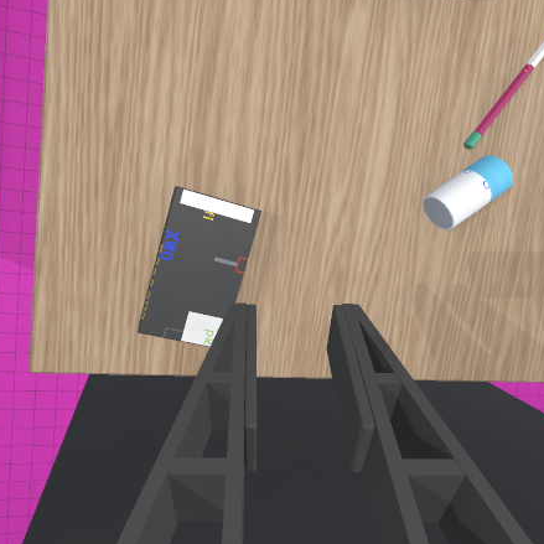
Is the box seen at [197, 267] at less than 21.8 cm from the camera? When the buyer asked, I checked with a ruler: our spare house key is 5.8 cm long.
nope
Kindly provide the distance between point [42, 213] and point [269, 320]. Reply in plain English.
As the crow flies, point [42, 213] to point [269, 320] is 18.2 cm.
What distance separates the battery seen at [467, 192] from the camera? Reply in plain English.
The range from the camera to the battery seen at [467, 192] is 31.9 cm.
